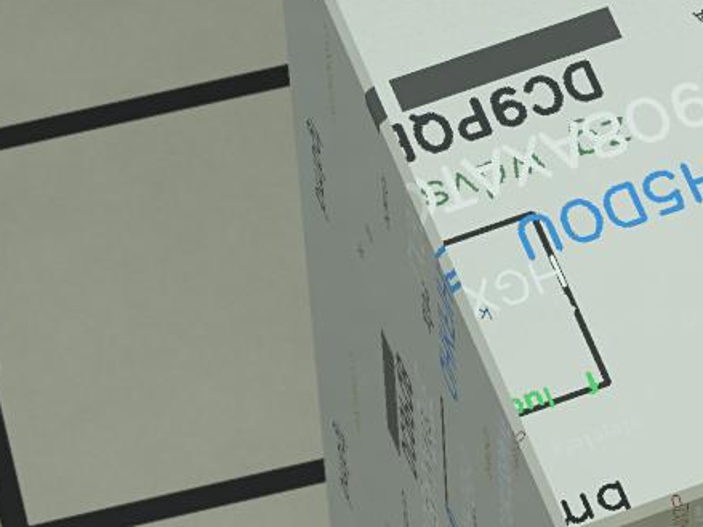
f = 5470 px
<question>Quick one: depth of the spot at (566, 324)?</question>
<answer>About 441 mm</answer>
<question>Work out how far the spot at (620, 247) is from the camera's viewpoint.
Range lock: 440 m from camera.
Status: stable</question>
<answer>Roughly 444 mm. The 440 m figure must have the wrong number or unit.</answer>
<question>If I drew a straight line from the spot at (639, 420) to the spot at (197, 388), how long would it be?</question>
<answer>About 222 mm</answer>
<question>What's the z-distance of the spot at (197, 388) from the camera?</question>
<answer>About 654 mm</answer>
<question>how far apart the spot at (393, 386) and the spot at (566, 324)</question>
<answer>About 55 mm</answer>
